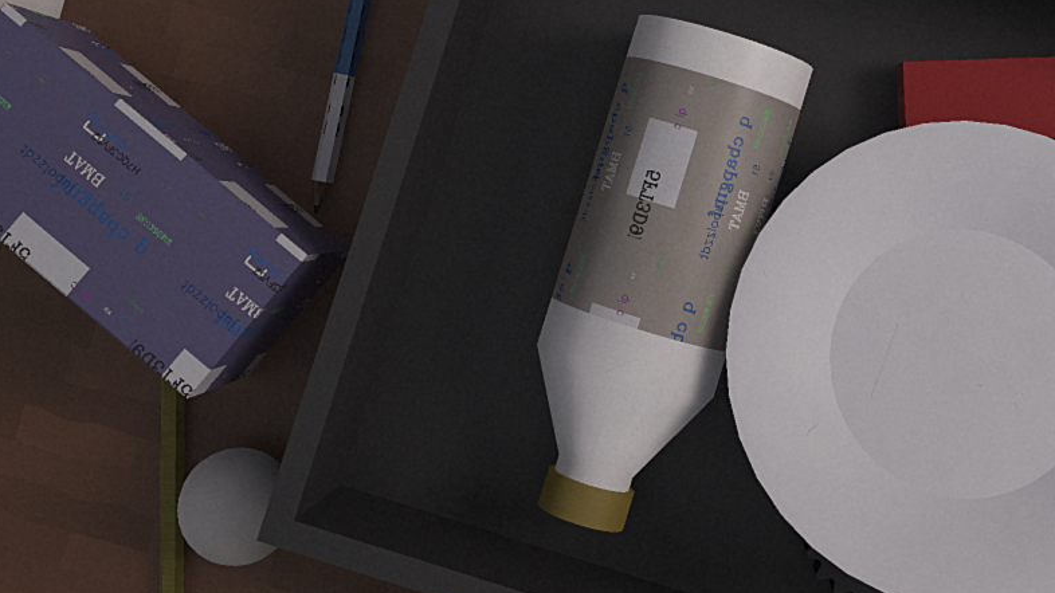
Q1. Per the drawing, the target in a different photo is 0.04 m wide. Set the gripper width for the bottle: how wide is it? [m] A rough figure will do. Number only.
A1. 0.06

